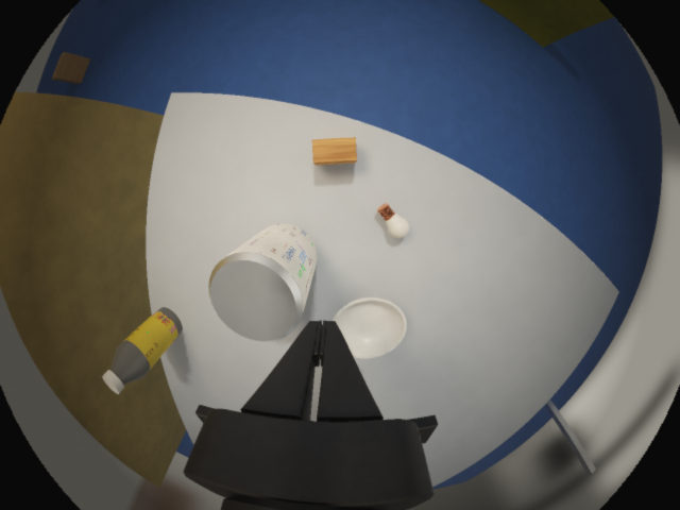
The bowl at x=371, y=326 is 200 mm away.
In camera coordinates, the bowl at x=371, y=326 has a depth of 200 mm.
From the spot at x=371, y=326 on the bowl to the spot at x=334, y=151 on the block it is 151 mm.
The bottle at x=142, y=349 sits 142 mm from the camera.
